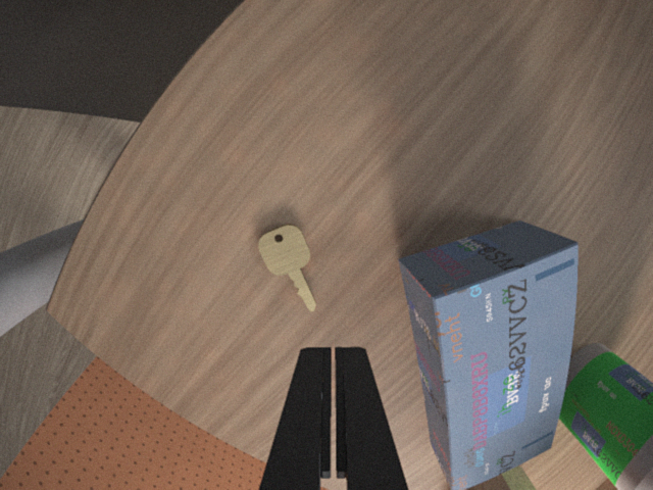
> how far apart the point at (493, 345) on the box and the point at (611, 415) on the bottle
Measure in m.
That's roughly 0.13 m.
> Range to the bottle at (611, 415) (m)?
Its depth is about 0.137 m.
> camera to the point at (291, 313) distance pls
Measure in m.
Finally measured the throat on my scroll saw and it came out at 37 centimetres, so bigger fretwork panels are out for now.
Estimated at 0.165 m.
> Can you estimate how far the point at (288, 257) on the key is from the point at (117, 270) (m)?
Around 0.092 m.
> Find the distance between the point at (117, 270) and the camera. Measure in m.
Roughly 0.152 m.
